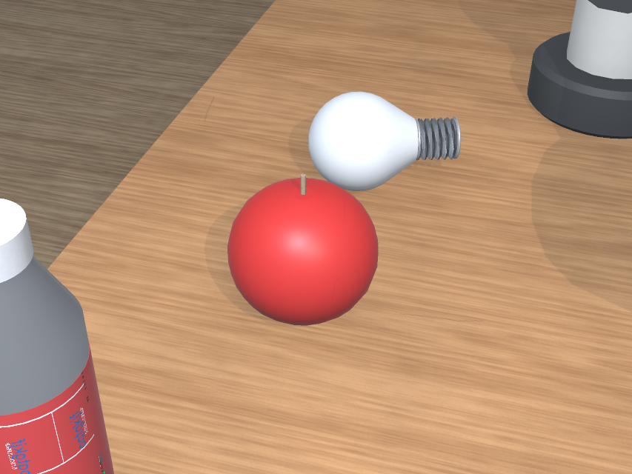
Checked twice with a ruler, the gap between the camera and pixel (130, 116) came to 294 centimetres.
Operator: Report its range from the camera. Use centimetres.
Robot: Using the given value, 294 cm.
